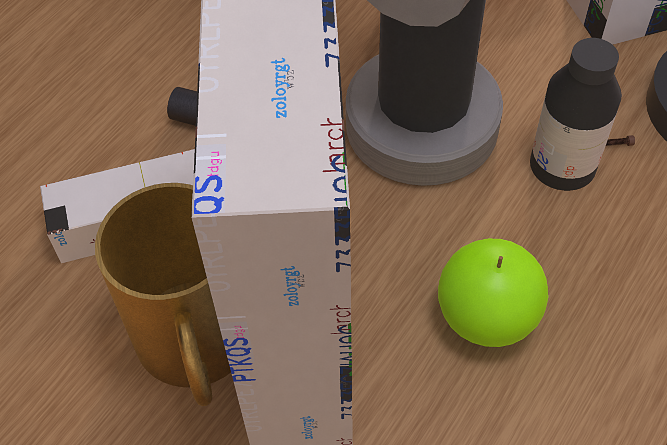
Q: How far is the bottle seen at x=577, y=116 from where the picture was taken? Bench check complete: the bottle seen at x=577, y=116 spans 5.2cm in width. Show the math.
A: Actual size ≈ 5.2 cm (given)
Edge pixels: (543, 102), (612, 125)
Size in the image = √((612 − 543)² + (125 − 102)²) = 73 px
Focal length ≈ 940 px
Distance = focal length × actual size / size in the image = 940 × 5.2 / 73 = 67.0 cm
